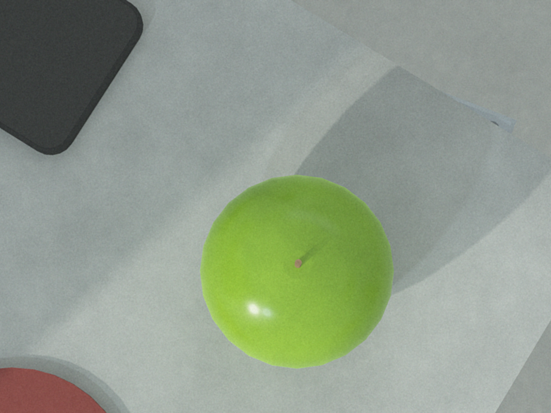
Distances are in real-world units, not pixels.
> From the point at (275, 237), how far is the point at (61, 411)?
5 in
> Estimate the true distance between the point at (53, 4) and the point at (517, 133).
It's about 27.8 in.
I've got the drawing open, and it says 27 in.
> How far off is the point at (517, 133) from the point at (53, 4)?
From what you told me, 27 in.
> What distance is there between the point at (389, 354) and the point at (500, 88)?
It comes to 26.3 in.
